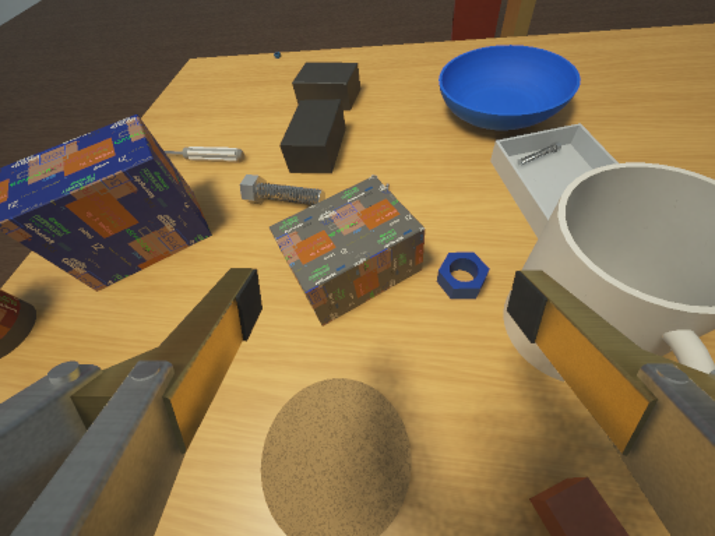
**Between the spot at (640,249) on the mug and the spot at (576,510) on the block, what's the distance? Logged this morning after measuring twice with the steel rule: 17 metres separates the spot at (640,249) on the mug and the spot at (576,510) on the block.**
17 metres can't be right. It looks like about 0.149 metres.

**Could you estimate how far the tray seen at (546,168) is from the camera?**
0.31 metres

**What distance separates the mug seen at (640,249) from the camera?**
0.199 metres

